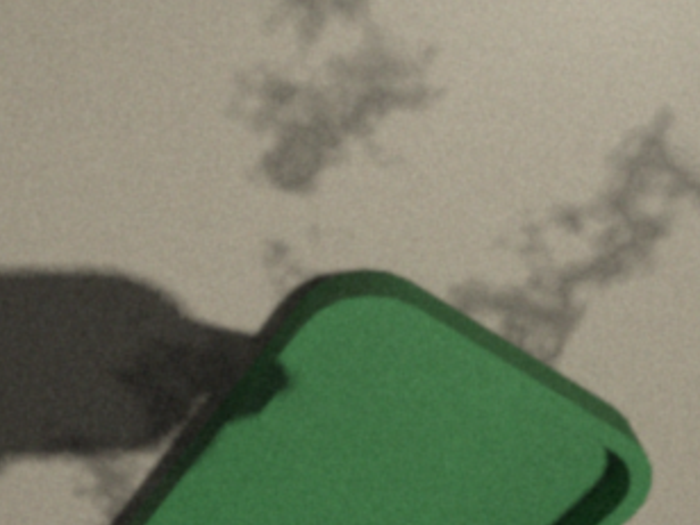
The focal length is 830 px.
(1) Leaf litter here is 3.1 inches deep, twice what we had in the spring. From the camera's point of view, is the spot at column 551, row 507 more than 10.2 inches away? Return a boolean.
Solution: False
